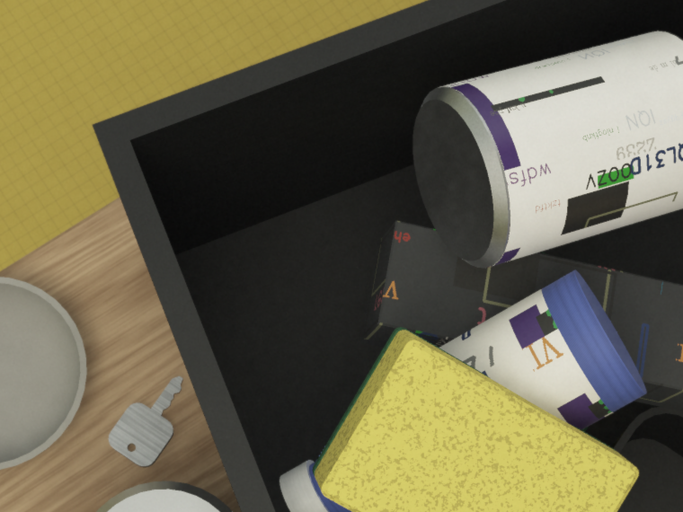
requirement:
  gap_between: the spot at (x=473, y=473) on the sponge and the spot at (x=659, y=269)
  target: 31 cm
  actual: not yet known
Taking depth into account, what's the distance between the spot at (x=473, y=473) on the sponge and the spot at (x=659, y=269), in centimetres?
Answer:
23.7
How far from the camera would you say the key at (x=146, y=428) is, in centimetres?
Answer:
83.8
